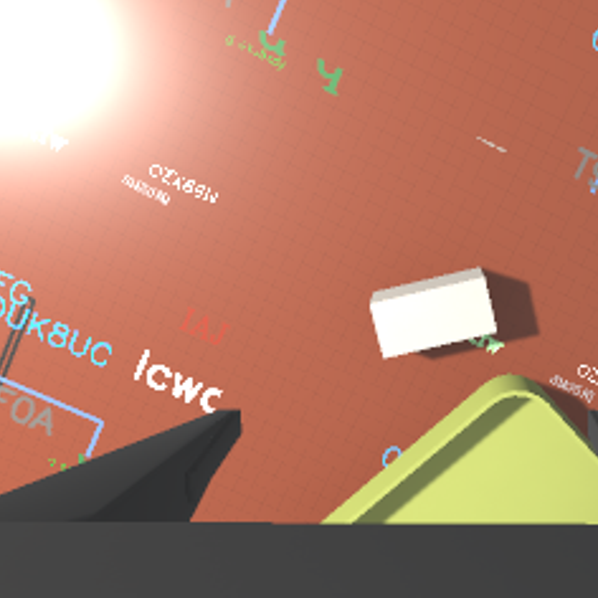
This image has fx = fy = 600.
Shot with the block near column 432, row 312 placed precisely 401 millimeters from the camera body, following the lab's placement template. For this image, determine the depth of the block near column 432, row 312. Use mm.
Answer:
401 millimeters
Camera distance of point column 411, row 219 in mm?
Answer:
423 millimeters
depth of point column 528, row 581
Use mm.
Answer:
88 millimeters
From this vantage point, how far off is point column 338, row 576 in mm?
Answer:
95 millimeters
